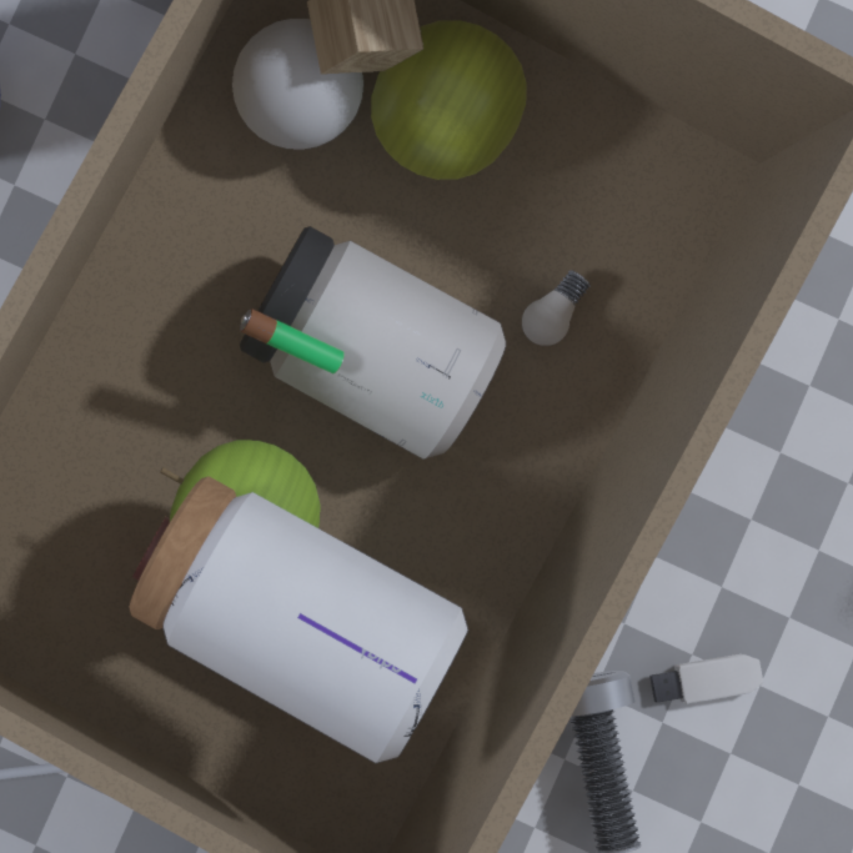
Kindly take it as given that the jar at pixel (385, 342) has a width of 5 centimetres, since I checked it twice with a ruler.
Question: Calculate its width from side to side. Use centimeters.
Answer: 5 centimetres

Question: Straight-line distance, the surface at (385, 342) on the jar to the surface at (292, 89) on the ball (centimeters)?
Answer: 9 centimetres

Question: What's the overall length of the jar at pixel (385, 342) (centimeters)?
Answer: 7 centimetres

